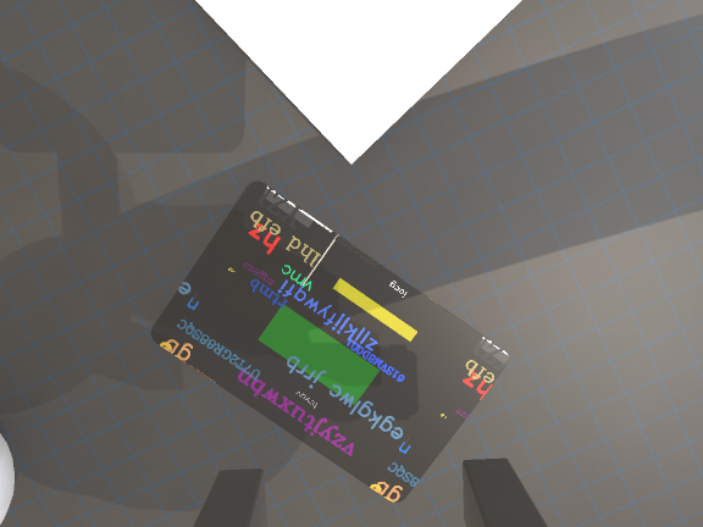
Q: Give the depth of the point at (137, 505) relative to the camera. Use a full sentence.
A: The distance between the lens and the point at (137, 505) is 217 mm.
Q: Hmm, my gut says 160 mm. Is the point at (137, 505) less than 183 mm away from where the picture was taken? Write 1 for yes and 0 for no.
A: 0
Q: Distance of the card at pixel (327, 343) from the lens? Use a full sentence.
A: The card at pixel (327, 343) has a depth from the camera of 208 mm.
